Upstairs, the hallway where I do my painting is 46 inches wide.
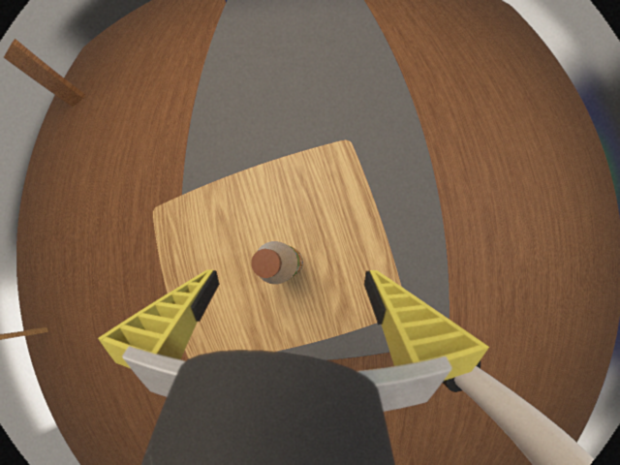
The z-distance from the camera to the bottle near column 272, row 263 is 9 inches.
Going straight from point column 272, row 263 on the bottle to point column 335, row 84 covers 16 inches.
